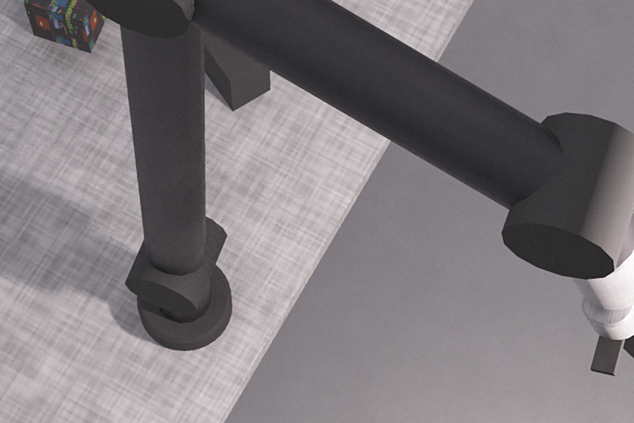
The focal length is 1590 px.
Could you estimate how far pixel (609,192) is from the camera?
Around 1005 mm.
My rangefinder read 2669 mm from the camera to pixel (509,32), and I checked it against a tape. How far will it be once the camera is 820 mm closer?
Going by the figure you gave, it's 1849 mm.
